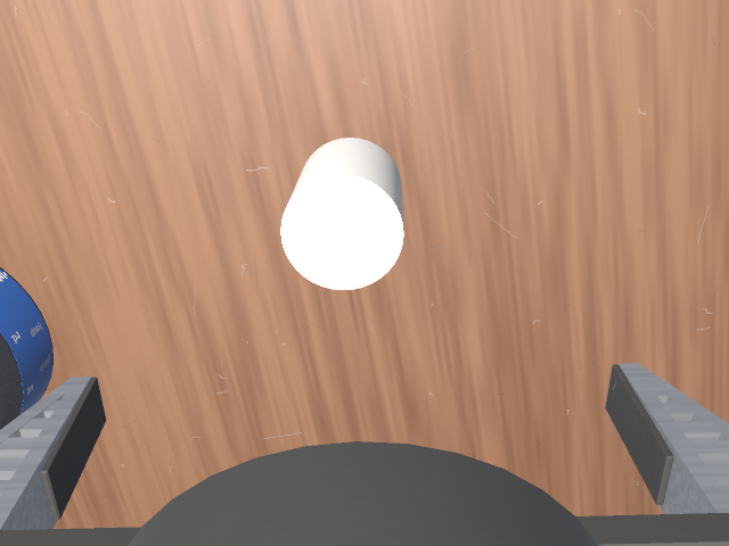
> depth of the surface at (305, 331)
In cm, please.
28.3
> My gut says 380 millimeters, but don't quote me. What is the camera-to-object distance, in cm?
28.3
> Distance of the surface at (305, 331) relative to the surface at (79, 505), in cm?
13.7
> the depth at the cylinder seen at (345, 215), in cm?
21
